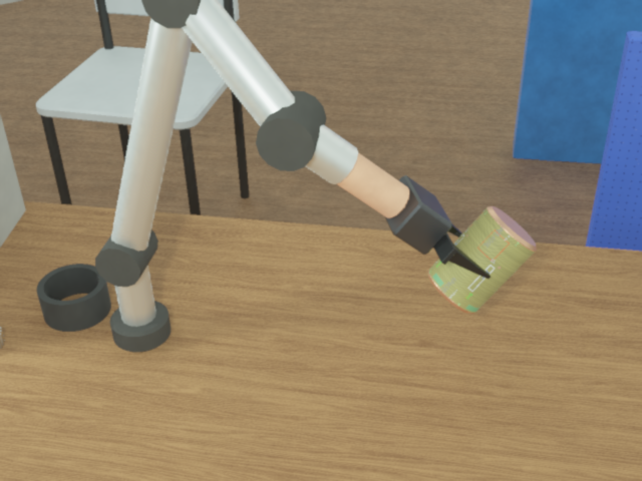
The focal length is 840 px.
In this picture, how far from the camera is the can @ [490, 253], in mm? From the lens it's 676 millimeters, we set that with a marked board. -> 676 mm.
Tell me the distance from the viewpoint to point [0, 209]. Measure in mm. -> 959 mm.
